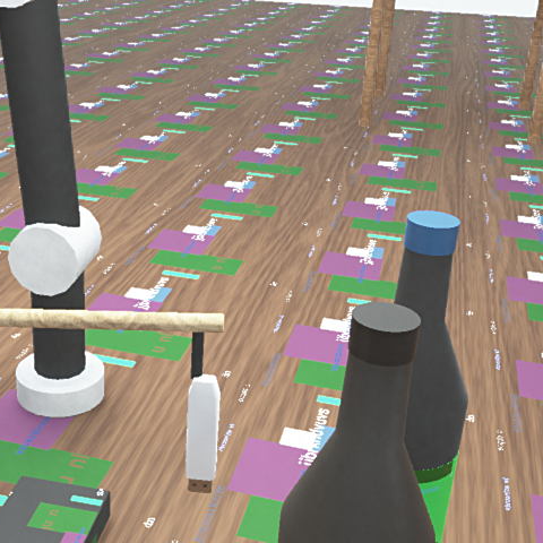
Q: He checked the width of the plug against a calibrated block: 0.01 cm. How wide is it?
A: It looks closer to 0.01 m, so I'd double-check that 0.01 cm.
